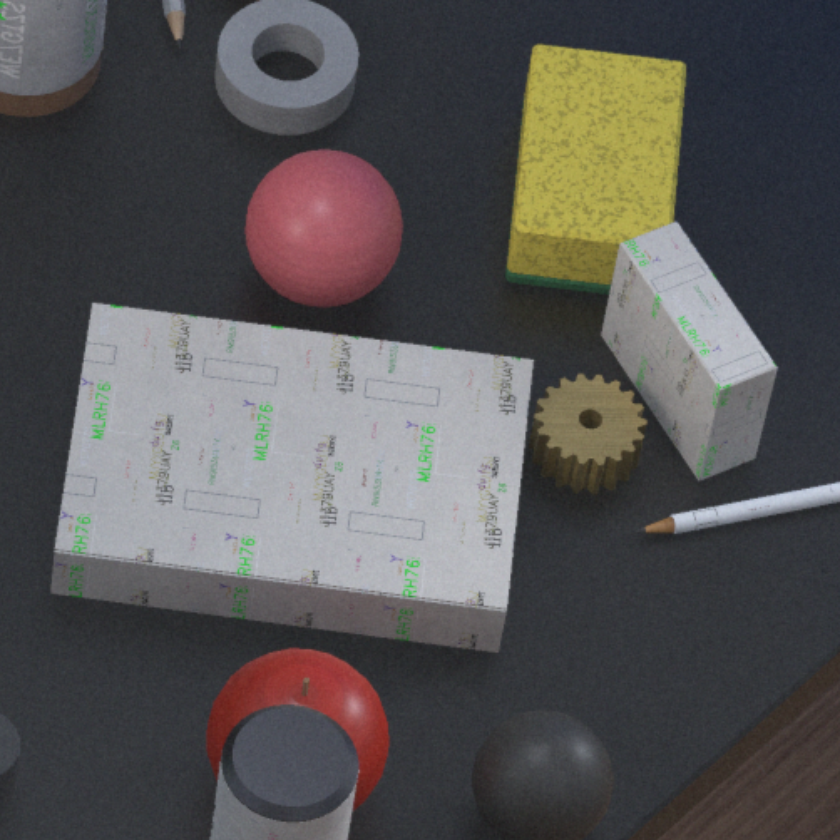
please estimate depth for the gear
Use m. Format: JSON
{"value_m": 2.7}

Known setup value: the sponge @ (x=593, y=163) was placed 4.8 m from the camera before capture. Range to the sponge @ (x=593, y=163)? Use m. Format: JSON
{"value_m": 4.8}

